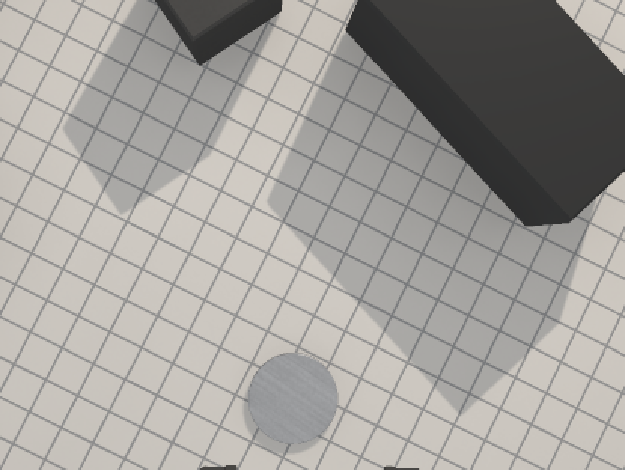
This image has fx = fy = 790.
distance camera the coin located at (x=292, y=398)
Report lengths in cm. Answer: 21 cm from the camera.
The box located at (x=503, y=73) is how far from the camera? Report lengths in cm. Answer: It's about 18.6 cm away.
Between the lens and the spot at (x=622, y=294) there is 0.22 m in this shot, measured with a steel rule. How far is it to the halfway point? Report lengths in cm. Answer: It works out to 11 cm.
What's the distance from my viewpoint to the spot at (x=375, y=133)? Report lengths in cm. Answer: Depth: 21.6 cm.
